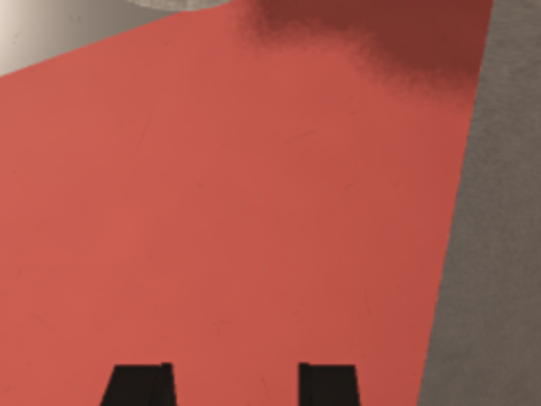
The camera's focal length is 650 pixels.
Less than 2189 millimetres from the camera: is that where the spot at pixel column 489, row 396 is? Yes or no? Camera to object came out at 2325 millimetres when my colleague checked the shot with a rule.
No
